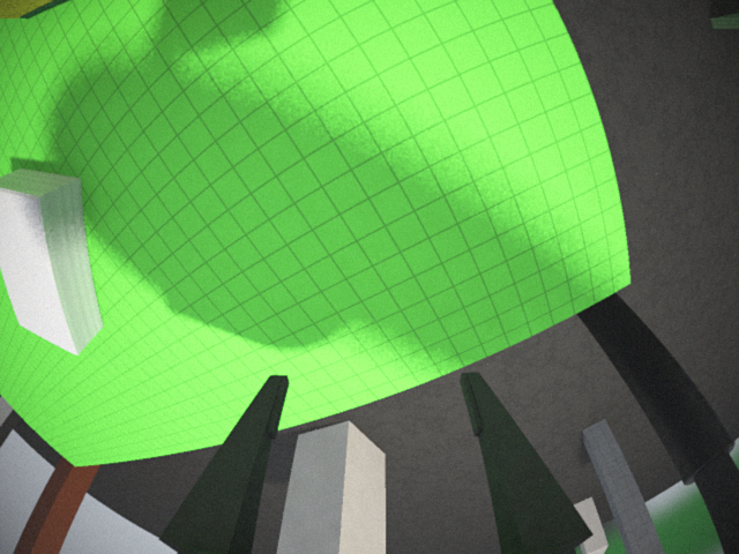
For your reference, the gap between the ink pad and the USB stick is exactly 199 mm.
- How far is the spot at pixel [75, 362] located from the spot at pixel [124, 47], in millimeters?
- 179 mm
